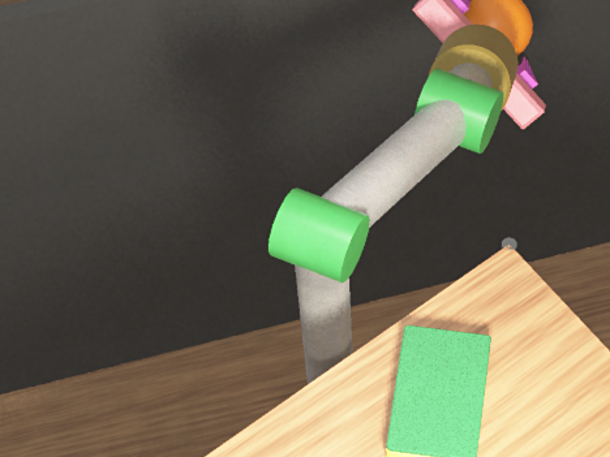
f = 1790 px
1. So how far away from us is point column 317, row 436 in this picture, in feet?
Point column 317, row 436 has a depth from the camera of 4.2 feet.
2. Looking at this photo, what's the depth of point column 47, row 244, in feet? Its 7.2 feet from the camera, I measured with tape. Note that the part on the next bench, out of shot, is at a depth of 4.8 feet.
The z-distance from the camera to point column 47, row 244 is 7.2 feet.
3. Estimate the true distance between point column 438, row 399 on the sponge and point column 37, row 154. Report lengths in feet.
The distance from point column 438, row 399 on the sponge to point column 37, row 154 is 2.9 feet.
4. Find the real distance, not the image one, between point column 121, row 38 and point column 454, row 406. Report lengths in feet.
Measured in 3D, the distance from point column 121, row 38 to point column 454, row 406 is 2.5 feet.
